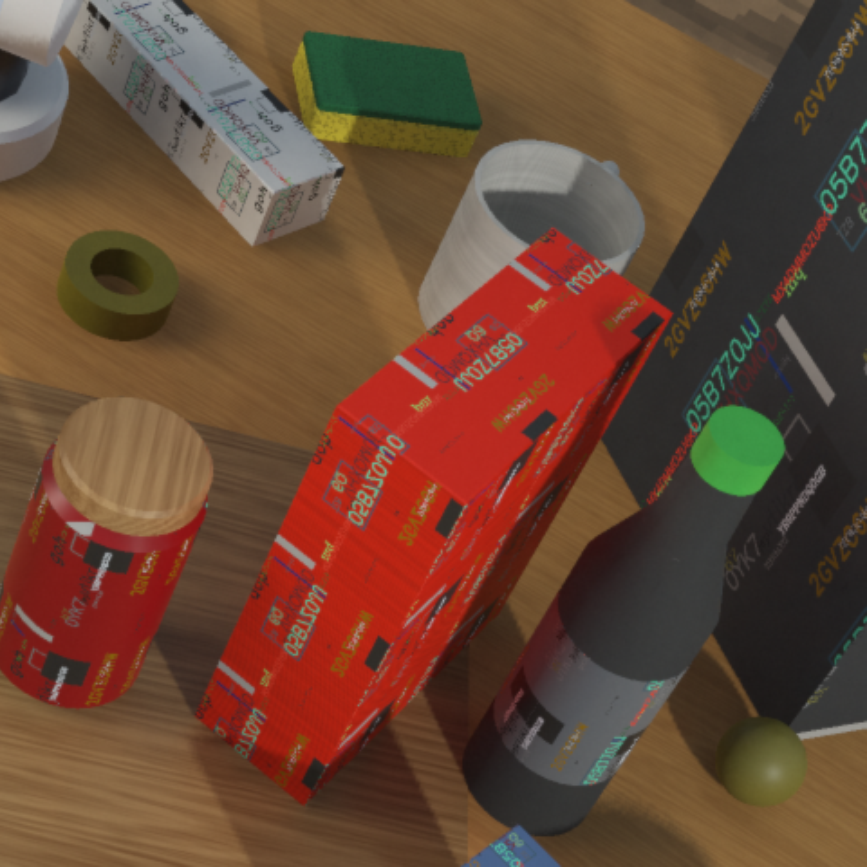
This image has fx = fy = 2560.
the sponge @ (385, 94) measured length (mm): 99
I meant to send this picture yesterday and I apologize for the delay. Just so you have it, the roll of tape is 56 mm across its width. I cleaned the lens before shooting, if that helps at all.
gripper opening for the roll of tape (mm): 56
